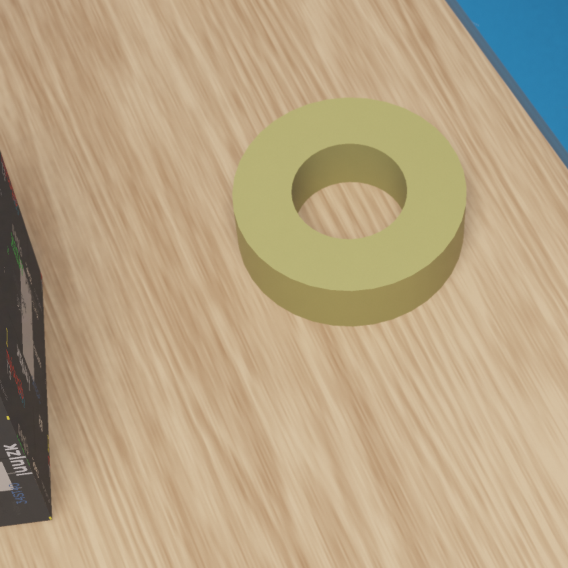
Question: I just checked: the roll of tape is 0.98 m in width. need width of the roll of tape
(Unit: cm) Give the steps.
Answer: 0.98 m can't be right, so I'll go by the picture.
Depth ≈ 45.5 cm
Edge pixels: (233, 211), (465, 211)
Span in pixels = 465 - 233 = 232 px
Focal length ≈ 1670 px
Actual span = depth · span in pixels / focal length = 45.5 · 232 / 1670 = 6.3 cm
